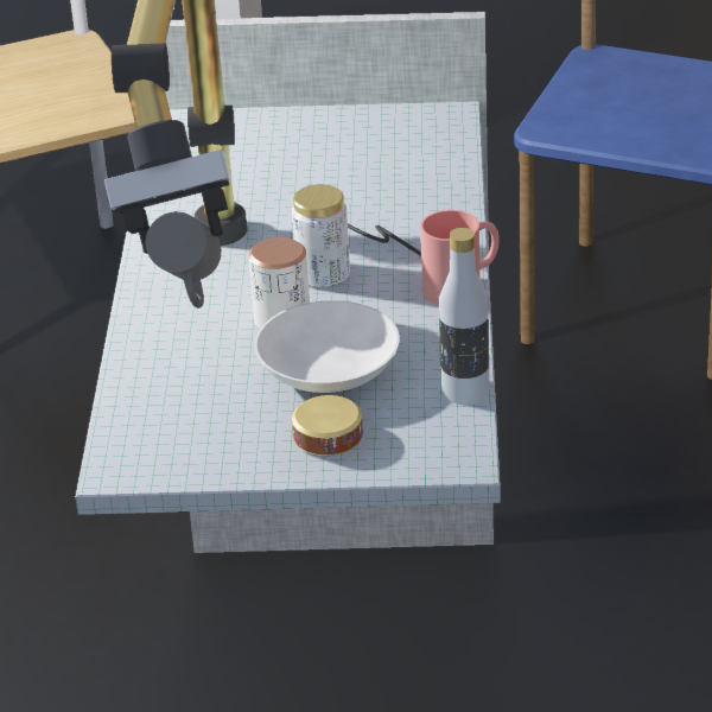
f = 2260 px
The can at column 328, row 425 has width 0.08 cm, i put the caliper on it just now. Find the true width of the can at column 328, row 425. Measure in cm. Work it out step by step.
0.08 cm can't be right, so I'll go by the picture.
Depth ≈ 272.6 cm
Edges: (292, 425), (362, 425)
Apparent span = 362 - 292 = 70 px
Actual span = depth * apparent span / focal length = 272.6 * 70 / 2260 = 8.4 cm
